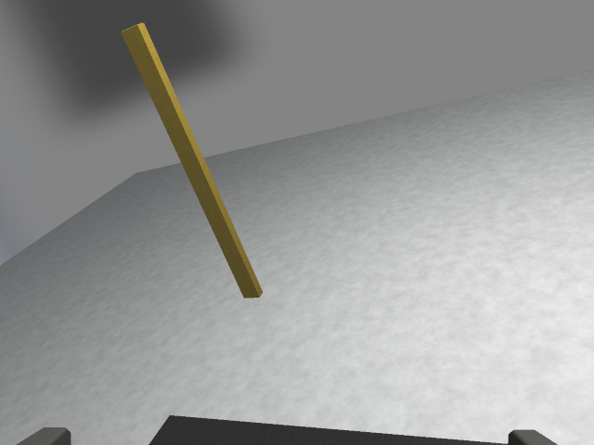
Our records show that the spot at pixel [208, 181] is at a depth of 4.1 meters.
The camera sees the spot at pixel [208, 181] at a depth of 4.1 meters.
